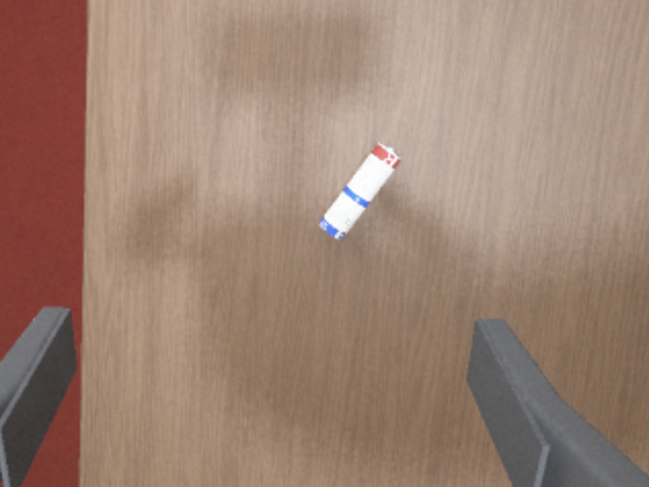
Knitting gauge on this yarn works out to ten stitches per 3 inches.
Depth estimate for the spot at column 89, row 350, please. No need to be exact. 19 inches
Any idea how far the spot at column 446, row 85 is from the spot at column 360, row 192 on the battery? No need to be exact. 3 inches
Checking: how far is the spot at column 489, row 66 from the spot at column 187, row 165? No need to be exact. 8 inches
